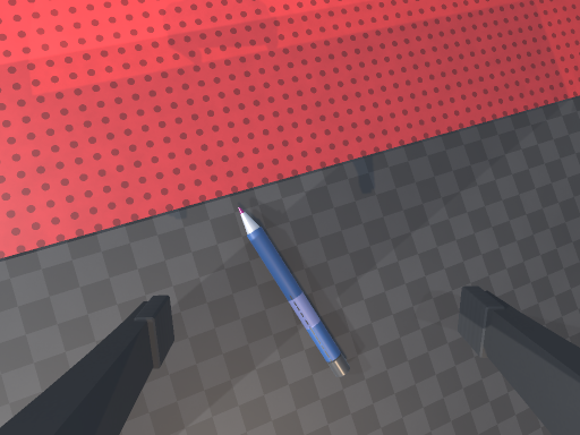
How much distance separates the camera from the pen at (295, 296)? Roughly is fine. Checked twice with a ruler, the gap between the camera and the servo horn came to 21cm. Estimated at 20cm.
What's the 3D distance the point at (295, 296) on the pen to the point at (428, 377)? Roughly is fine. Around 11cm, point to point.
